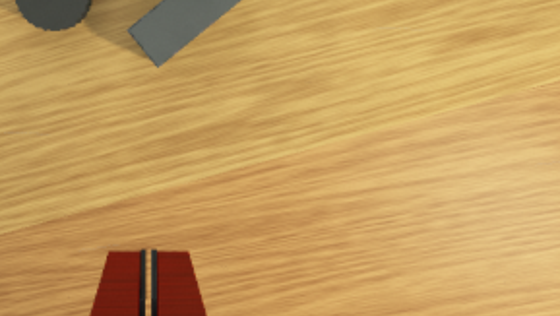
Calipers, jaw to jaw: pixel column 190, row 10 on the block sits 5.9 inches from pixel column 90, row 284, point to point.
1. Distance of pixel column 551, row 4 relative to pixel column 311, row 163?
5.4 inches
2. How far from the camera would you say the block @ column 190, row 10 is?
11.6 inches
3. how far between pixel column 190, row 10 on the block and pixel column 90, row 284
5.9 inches
